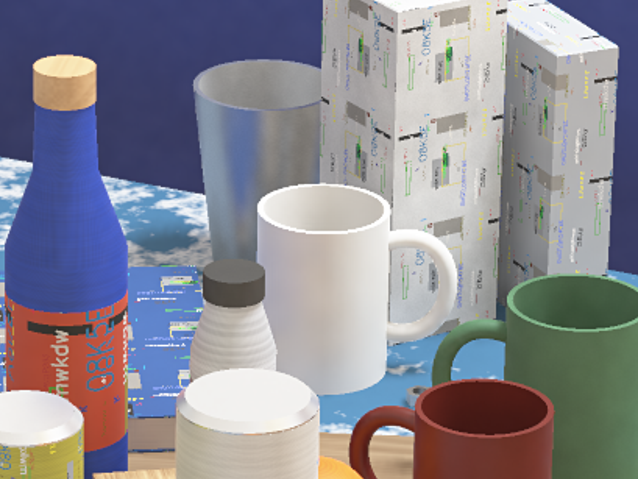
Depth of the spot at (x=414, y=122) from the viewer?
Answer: 7.2 feet
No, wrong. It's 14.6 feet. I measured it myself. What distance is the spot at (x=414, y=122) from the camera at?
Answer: 14.6 feet
